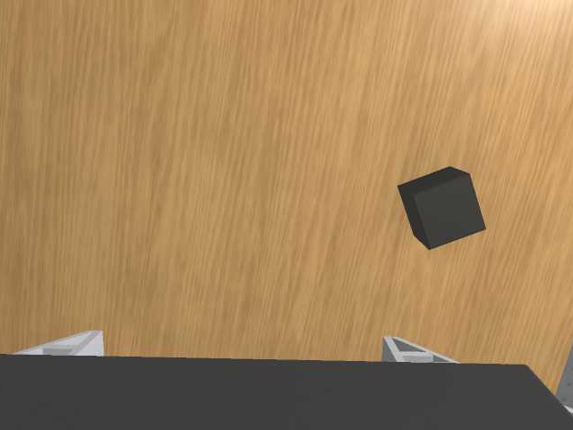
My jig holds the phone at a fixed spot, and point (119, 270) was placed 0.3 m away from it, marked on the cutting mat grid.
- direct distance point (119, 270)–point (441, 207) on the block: 0.19 m
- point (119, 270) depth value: 0.3 m
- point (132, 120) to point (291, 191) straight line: 0.1 m
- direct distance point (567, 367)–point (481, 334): 1.01 m
